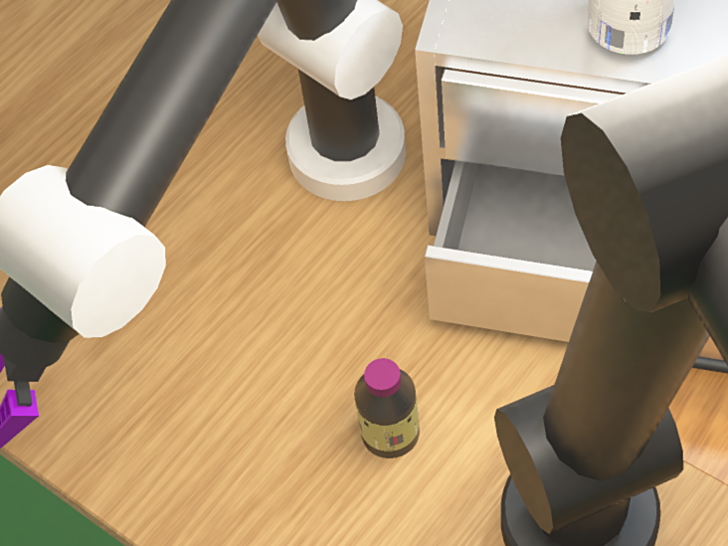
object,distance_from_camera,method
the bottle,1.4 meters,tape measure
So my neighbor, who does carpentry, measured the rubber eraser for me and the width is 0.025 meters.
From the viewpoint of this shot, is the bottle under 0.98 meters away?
no

